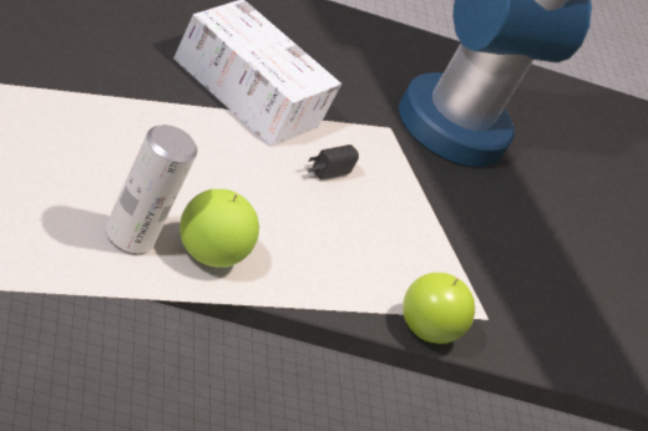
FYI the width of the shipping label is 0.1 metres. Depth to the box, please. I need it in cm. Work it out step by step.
Physical span ≈ 10.9 cm
Opposite edges: (226, 104), (285, 37)
Apparent span = √((285 - 226)² + (104 - 37)²) = 89 px
Focal length ≈ 1640 px
Depth = focal length × physical span / apparent span = 1640 × 10.9 / 89 = 200.9 cm
